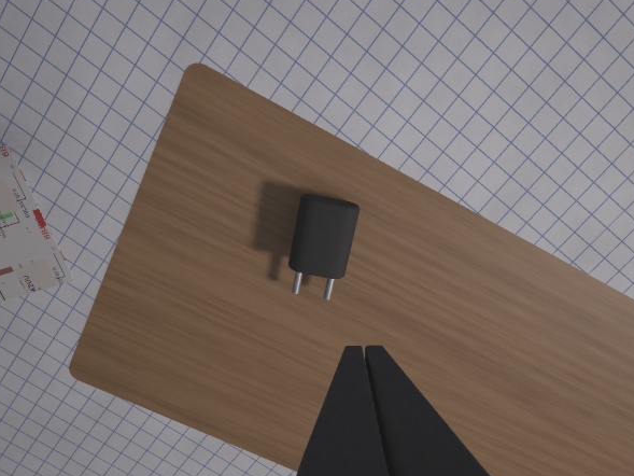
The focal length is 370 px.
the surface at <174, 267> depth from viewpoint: 22.8 cm.
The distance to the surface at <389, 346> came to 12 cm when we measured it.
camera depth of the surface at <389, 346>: 12 cm.
